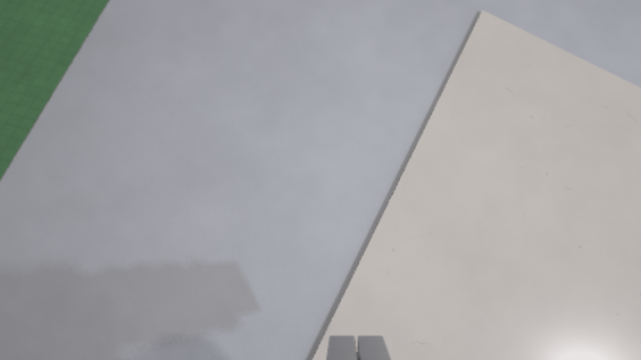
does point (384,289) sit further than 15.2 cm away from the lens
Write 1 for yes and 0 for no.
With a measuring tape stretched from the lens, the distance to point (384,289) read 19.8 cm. 1
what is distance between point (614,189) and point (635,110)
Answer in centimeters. 6.4 cm
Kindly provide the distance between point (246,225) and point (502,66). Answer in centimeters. 18.6 cm
